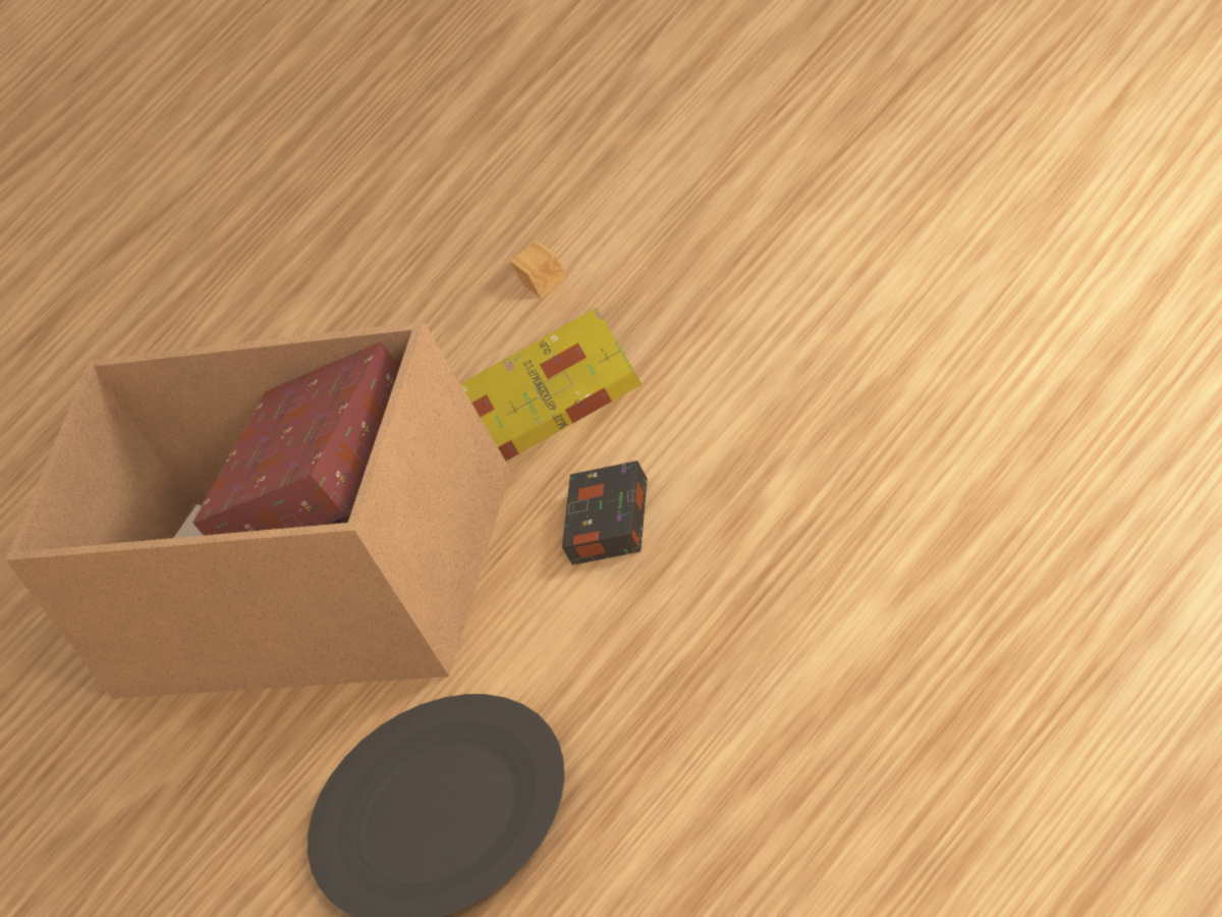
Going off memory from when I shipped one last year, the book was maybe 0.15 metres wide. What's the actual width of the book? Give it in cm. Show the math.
Distance ≈ 327.1 cm
Edge pixels: (483, 422), (620, 345)
Size in pixels = √((620 - 483)² + (422 - 345)²) = 157 px
Focal length ≈ 3220 px
Actual size = distance × size in pixels / focal length = 327.1 × 157 / 3220 = 15.9 cm
